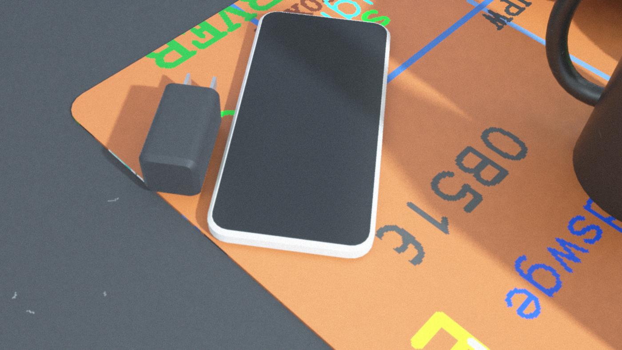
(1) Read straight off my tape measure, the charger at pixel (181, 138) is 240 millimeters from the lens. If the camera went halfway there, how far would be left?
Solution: 120 millimeters
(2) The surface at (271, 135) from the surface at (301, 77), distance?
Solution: About 33 millimeters
